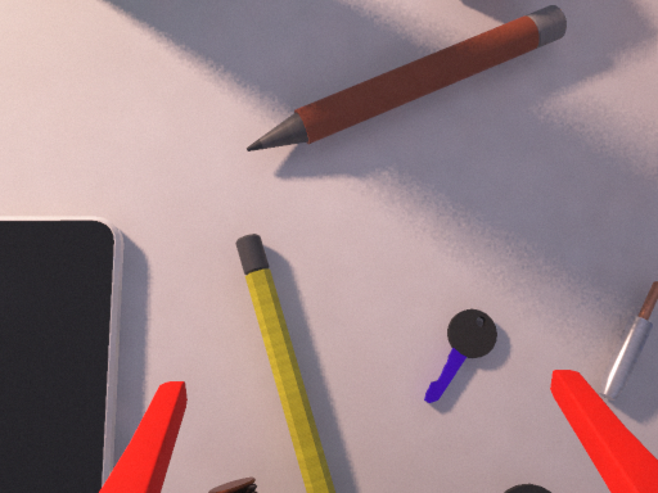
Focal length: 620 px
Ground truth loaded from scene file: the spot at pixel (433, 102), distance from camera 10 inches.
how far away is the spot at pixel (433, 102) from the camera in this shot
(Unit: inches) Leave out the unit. 10
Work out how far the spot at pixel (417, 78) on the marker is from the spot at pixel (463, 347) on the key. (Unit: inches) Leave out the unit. 4.1
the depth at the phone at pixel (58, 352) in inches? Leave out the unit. 8.5
